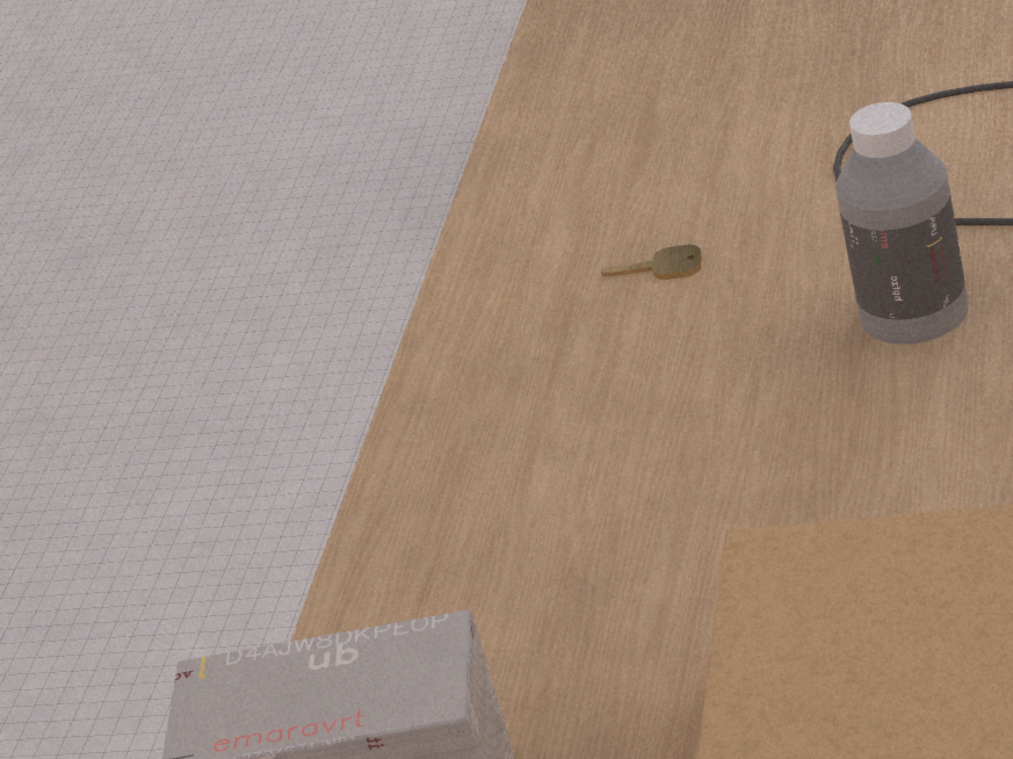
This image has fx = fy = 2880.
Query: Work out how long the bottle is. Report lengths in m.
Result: ~0.12 m
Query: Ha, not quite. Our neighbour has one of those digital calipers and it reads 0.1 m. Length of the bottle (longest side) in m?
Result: 0.1 m
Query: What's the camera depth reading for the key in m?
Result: ~1.25 m
